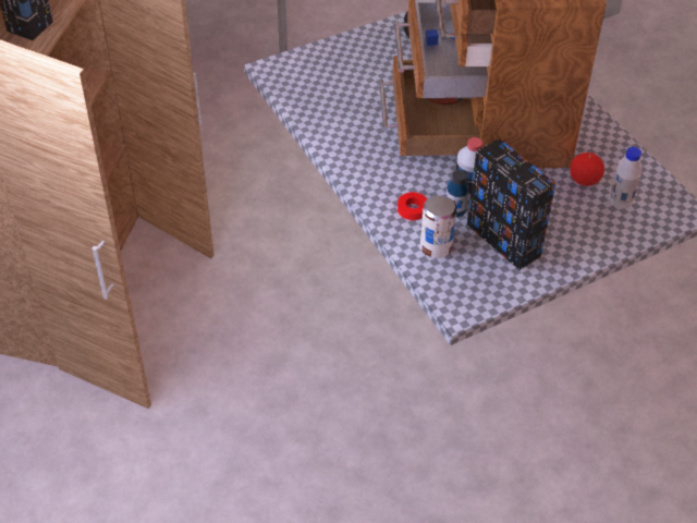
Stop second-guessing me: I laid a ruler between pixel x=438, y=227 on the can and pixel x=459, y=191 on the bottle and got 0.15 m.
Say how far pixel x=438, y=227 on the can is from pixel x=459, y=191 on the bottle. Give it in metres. 0.15 m
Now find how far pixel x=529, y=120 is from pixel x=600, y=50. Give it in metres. about 1.81 m
